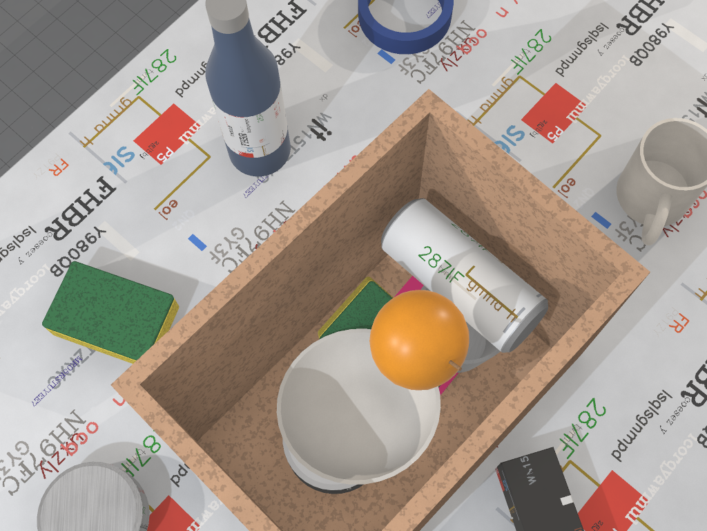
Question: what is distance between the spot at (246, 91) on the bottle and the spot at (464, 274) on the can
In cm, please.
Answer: 22.8 centimeters

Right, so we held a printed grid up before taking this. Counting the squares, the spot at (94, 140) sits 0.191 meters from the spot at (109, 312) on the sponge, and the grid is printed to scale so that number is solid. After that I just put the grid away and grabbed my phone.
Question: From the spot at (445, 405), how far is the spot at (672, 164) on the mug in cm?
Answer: 31.6 centimeters

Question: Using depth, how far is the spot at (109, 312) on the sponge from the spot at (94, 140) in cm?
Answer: 19.1 centimeters

